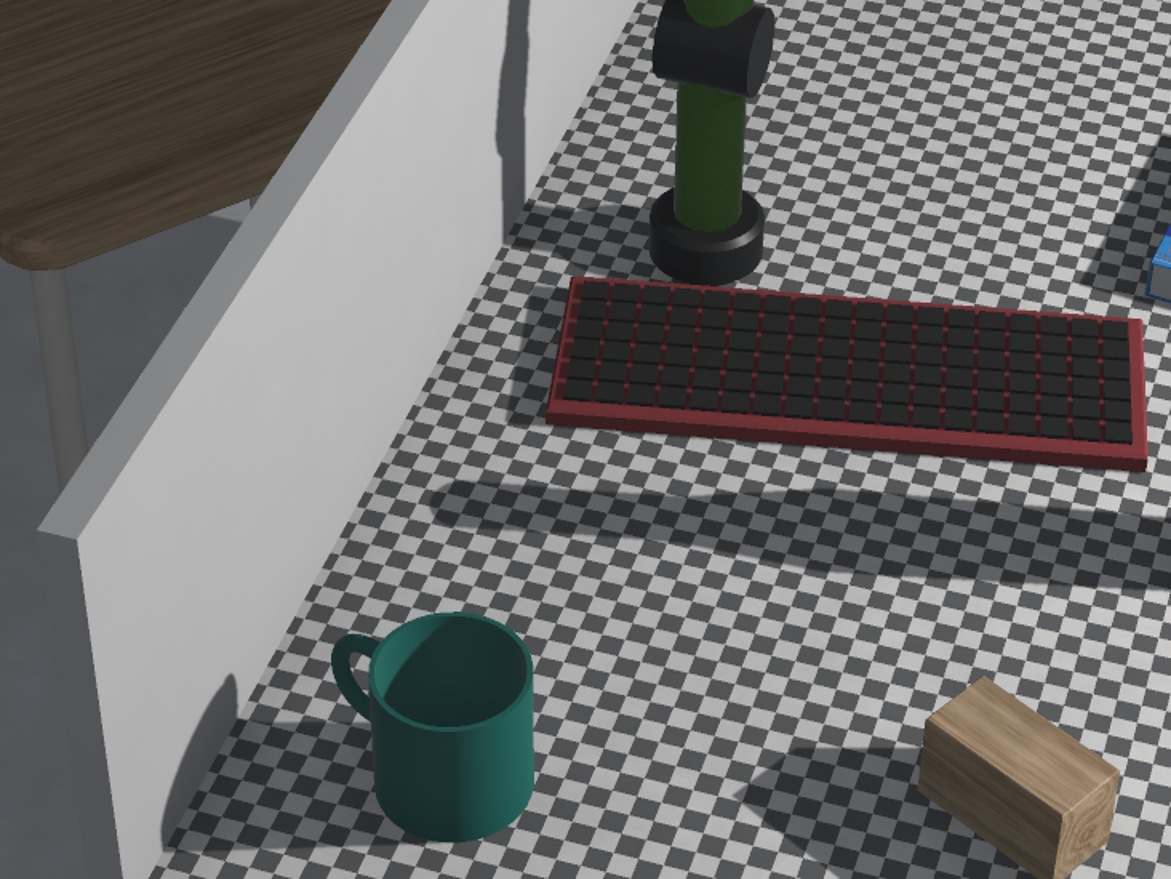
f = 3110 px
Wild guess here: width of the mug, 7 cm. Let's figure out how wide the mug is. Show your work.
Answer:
Depth ≈ 158.8 cm
Edge pixels: (374, 746), (534, 707)
Size in pixels = sqrt((534 - 374)^2 + (746 - 707)^2) = 165 px
Real size = depth * size in pixels / focal length = 158.8 * 165 / 3110 = 8.4 cm
